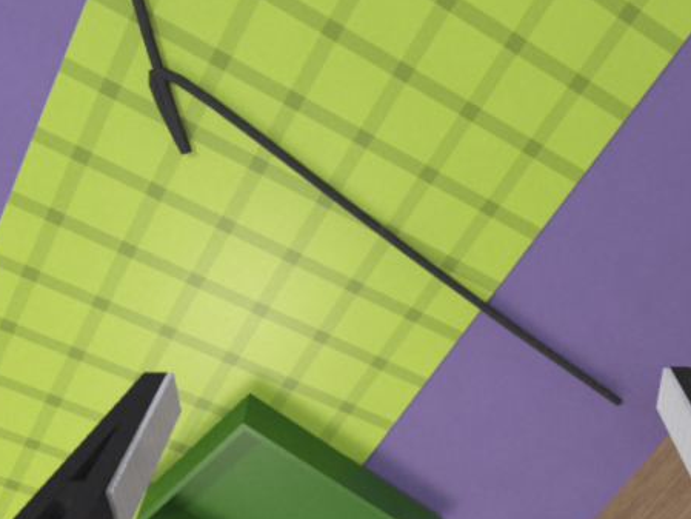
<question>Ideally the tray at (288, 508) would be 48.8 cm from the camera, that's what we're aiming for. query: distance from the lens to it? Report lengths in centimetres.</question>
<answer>46.4 cm</answer>
